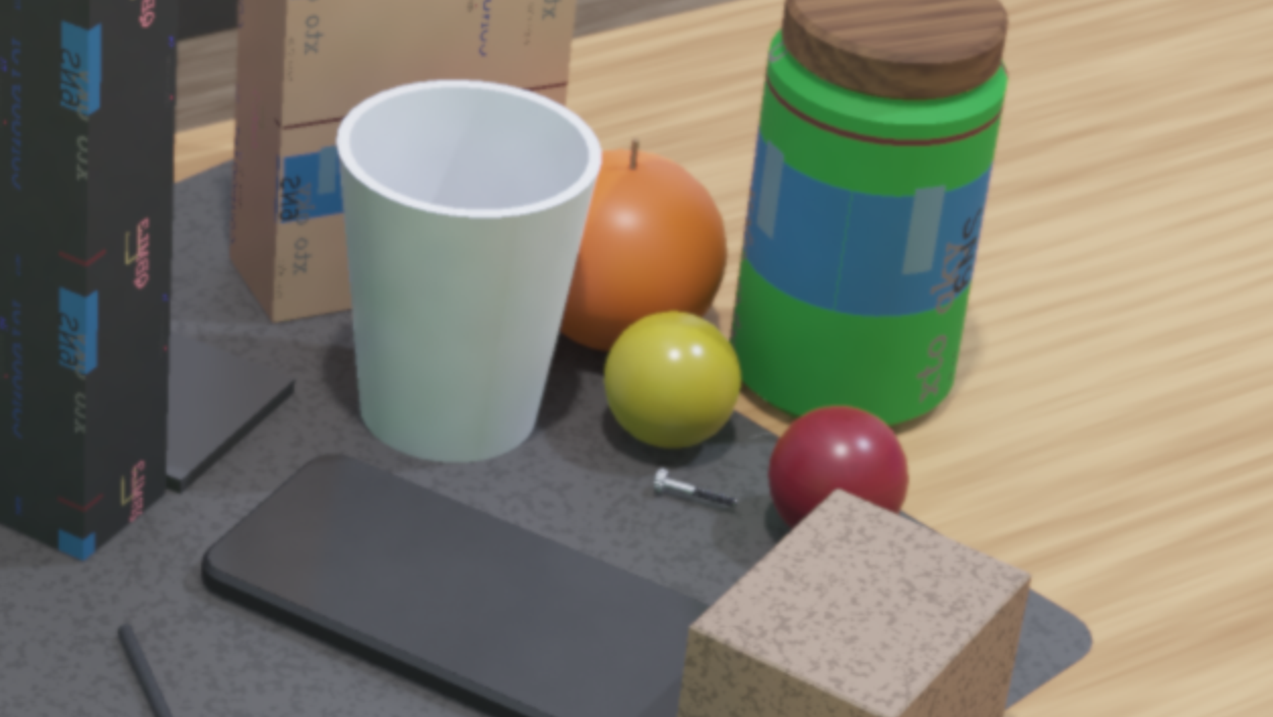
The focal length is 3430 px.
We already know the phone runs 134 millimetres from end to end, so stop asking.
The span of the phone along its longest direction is 134 millimetres.
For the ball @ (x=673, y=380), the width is 39 millimetres.
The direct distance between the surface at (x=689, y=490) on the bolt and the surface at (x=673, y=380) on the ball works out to 32 millimetres.
